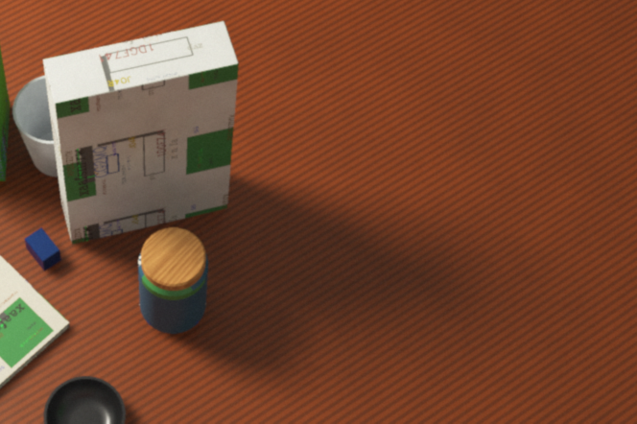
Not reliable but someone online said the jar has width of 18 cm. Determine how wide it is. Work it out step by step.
Distance ≈ 153.3 cm
Edges: (139, 280), (206, 280)
Apparent size = 206 − 139 = 67 px
Focal length ≈ 1450 px
Actual size = distance × apparent size / focal length = 153.3 × 67 / 1450 = 7.1 cm
